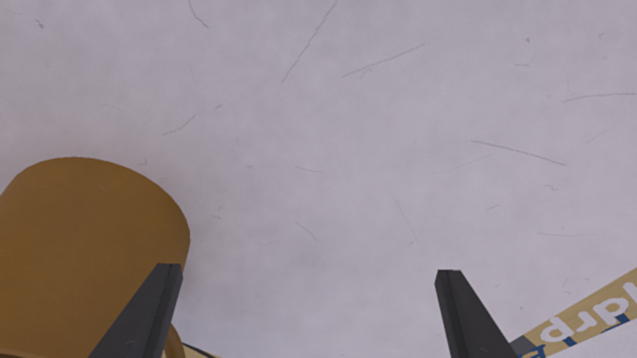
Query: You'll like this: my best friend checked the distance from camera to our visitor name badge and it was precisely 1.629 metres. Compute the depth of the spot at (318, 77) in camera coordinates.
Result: I'd estimate 0.205 metres.
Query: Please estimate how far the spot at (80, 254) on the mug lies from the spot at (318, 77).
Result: About 0.113 metres, straight-line.
